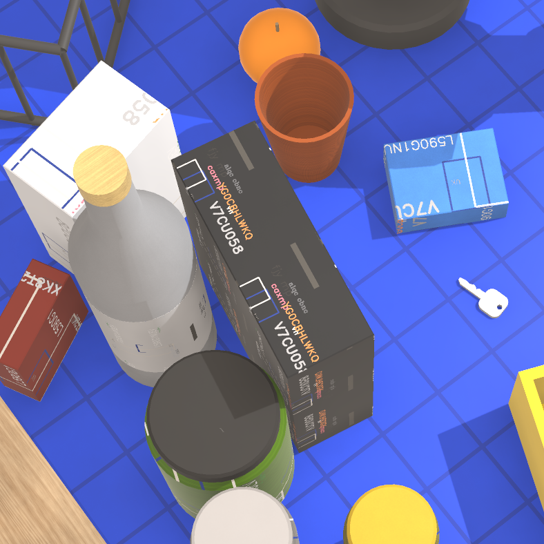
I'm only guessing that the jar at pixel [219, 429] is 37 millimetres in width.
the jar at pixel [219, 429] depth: 977 millimetres
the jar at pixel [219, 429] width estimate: 88 millimetres
